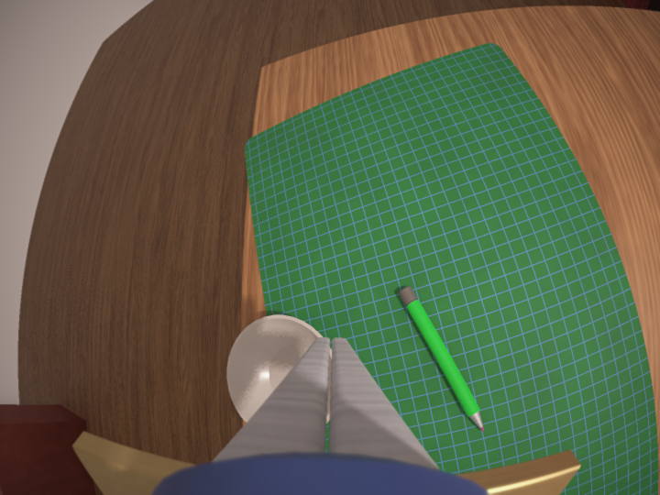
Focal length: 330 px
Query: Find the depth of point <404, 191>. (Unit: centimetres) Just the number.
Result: 30.2
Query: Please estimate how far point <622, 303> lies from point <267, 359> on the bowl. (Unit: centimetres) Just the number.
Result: 33.5
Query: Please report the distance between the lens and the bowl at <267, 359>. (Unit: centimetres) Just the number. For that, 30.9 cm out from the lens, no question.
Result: 30.9
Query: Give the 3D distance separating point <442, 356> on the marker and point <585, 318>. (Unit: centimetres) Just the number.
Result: 13.1
